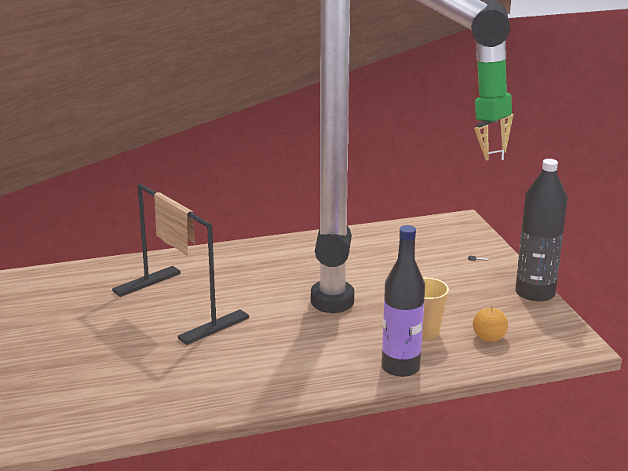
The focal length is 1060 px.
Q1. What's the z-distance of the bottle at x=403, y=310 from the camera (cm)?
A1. The distance between the lens and the bottle at x=403, y=310 is 197 cm.

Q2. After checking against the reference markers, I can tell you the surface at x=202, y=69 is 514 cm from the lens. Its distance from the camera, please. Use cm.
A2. The camera is separated from the surface at x=202, y=69 by 514 cm.

